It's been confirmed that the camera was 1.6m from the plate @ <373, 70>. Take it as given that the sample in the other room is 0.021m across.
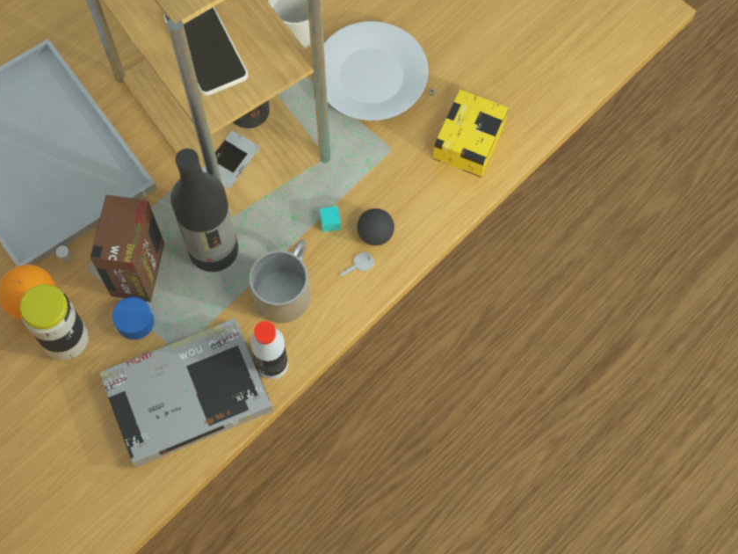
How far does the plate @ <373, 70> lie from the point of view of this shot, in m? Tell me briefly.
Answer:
The depth is 1.6m.
